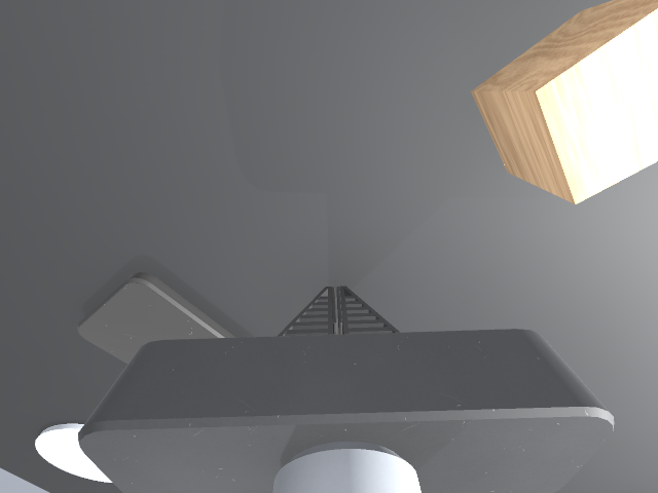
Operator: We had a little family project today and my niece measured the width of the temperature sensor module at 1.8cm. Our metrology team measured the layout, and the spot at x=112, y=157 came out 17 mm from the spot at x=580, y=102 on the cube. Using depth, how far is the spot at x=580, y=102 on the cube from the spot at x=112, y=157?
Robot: It looks closer to 16.6cm, so I'd double-check that 17 mm.
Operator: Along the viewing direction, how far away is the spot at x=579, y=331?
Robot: 16.2cm
